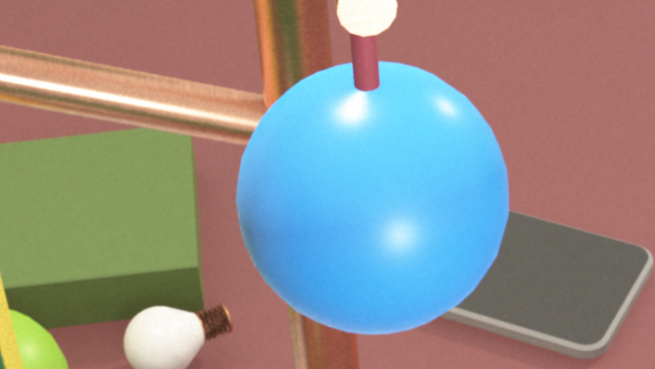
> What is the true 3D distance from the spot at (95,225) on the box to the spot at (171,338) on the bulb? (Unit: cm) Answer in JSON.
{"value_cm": 8.6}
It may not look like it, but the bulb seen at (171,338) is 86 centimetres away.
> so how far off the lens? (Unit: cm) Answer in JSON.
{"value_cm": 86}
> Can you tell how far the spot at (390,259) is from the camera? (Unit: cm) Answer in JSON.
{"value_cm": 27.2}
